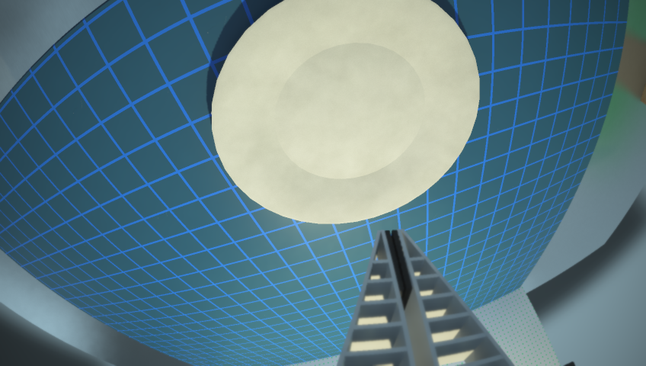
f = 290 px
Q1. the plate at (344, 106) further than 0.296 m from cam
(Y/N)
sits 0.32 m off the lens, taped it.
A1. Y

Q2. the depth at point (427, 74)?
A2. about 0.303 m

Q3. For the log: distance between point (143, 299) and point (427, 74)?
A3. about 0.709 m

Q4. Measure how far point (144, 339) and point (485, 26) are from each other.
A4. about 1.139 m

